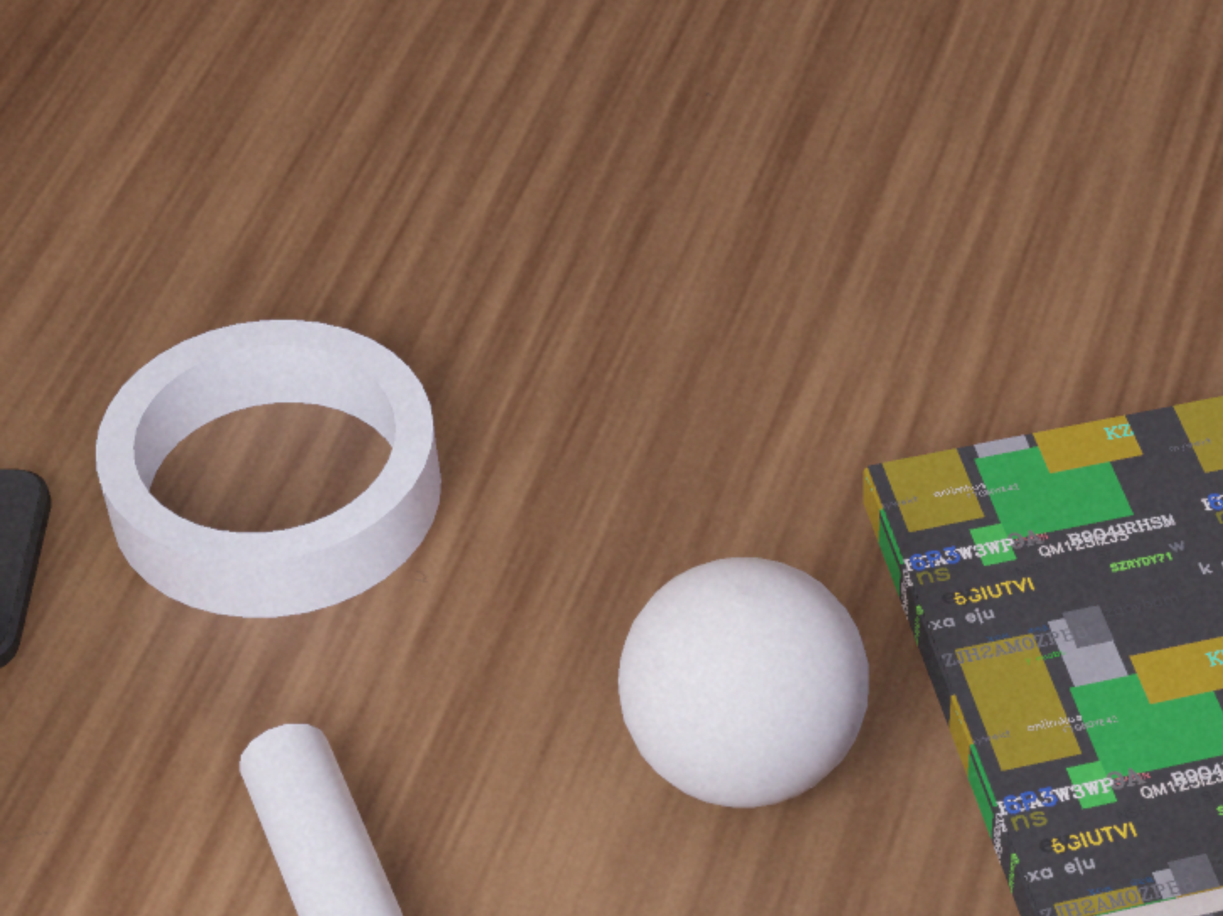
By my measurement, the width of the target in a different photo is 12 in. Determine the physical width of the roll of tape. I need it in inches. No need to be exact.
4 in, roughly.

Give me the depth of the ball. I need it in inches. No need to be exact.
31 in or so.

